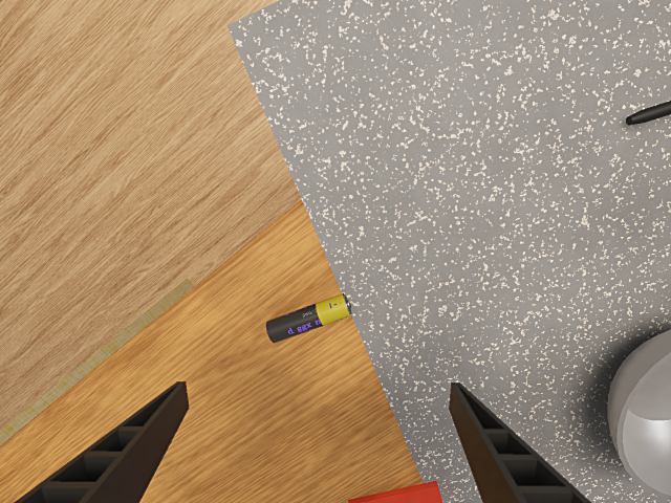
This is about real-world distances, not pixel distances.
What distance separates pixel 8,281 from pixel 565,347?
About 114.9 centimeters
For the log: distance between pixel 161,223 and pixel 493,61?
About 81.3 centimeters
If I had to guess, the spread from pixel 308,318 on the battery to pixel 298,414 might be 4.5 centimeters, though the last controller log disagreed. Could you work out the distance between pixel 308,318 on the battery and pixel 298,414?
About 8.1 centimeters
